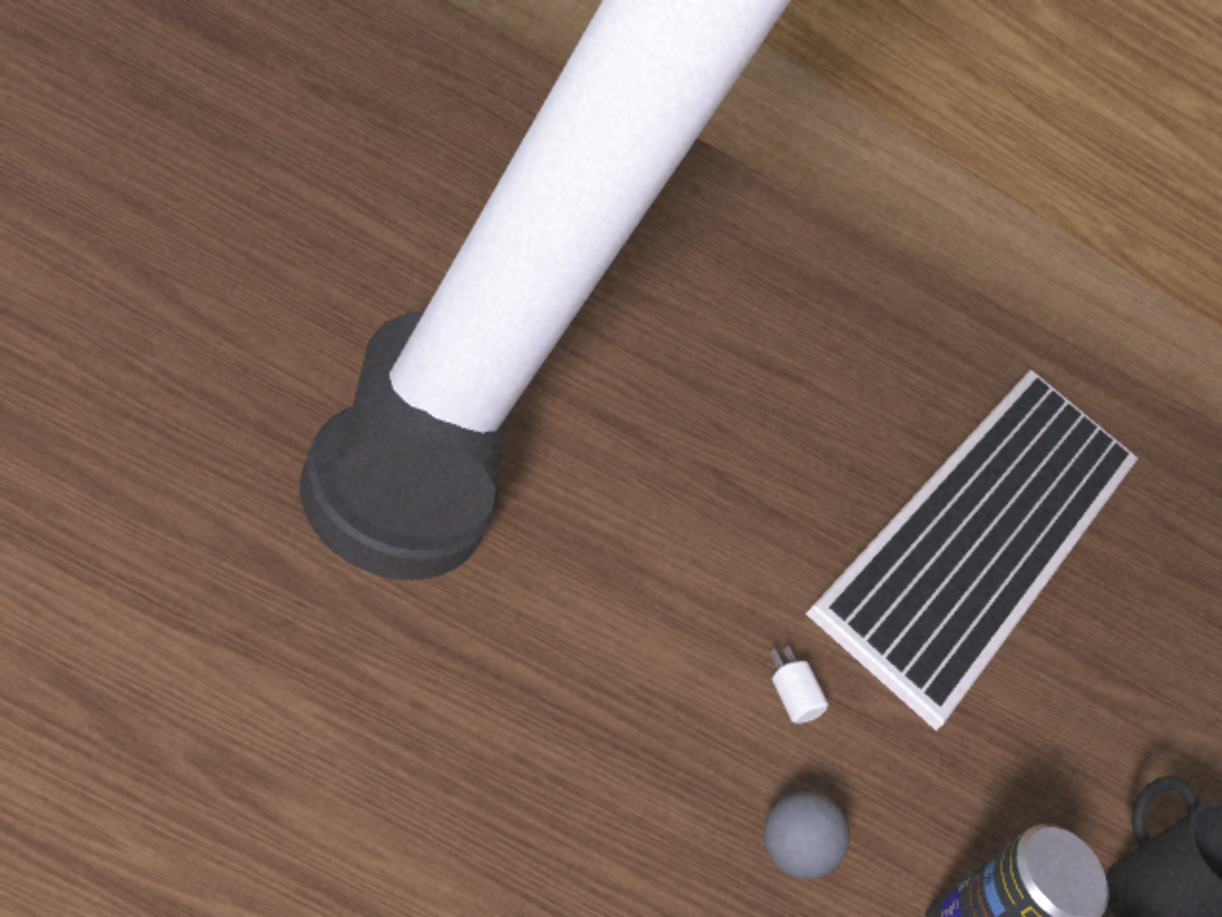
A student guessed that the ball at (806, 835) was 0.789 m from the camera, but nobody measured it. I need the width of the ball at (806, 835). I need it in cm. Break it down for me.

Depth ~ 96.6 cm
Opposite edges: (764, 834), (848, 834)
Span in the image = 848 - 764 = 84 px
Focal length ~ 1480 px
True span = depth * span in the image / focal length = 96.6 * 84 / 1480 = 5.5 cm
